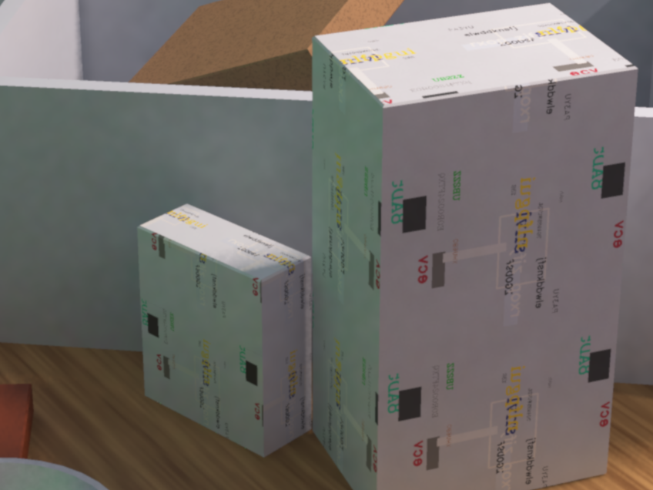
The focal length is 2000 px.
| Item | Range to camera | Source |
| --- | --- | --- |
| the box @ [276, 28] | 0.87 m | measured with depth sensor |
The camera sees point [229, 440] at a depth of 0.79 m.
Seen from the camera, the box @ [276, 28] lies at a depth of 0.87 m.
